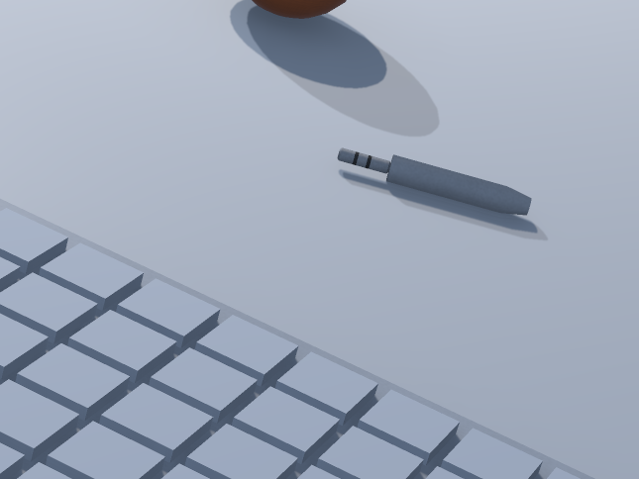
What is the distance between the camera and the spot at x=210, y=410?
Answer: The spot at x=210, y=410 sits 437 millimetres from the camera.
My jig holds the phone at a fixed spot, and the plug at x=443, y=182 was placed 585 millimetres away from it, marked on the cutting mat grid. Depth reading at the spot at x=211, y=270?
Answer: The spot at x=211, y=270 sits 523 millimetres from the camera.
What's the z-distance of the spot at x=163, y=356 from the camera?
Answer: Seen from the camera, the spot at x=163, y=356 lies at a depth of 454 millimetres.
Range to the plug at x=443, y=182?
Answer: The plug at x=443, y=182 sits 585 millimetres from the camera.
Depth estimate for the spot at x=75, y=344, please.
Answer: The distance from the camera to the spot at x=75, y=344 is 448 millimetres.
